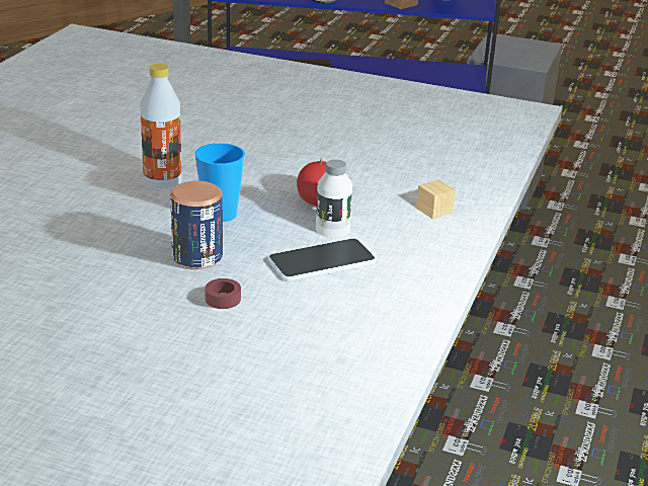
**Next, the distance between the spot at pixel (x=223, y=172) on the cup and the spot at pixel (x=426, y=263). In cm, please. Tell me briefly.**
About 34 centimetres, straight-line.

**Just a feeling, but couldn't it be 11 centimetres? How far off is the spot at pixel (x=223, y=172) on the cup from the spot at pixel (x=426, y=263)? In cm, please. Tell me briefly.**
Straight line: 34 centimetres.

